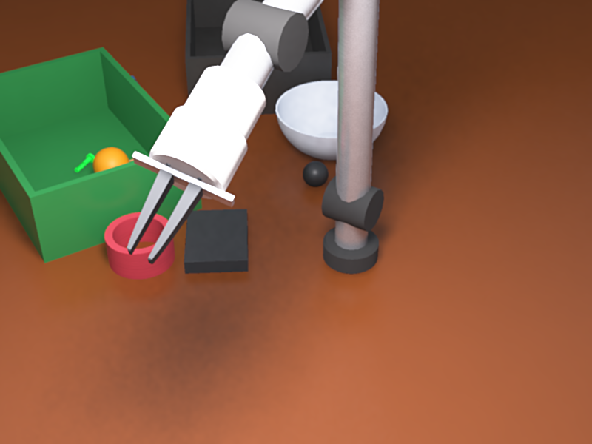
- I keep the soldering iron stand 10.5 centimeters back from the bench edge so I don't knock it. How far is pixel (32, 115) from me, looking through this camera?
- 160.3 centimeters.
